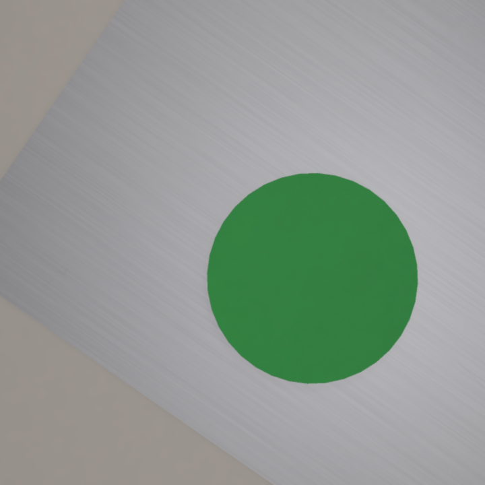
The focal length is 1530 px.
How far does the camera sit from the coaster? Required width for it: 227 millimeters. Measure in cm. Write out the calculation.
Real size ≈ 9.0 cm
Edge pixels: (229, 213), (395, 342)
Size in pixels = √((395 - 229)² + (342 - 213)²) = 210 px
Distance from the camera = focal length × real size / size in pixels = 1530 × 9.0 / 210 = 65.6 cm
